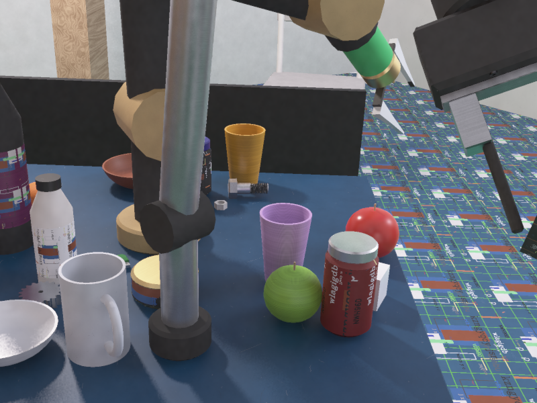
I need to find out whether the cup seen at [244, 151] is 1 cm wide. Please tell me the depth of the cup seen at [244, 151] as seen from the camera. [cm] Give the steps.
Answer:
Real size ≈ 6.1 cm
Endpoints: (227, 153), (261, 153)
Size in pixels = 261 - 227 = 34 px
Focal length ≈ 630 px
Distance = focal length * real size / size in pixels = 630 * 6.1 / 34 = 113.0 cm
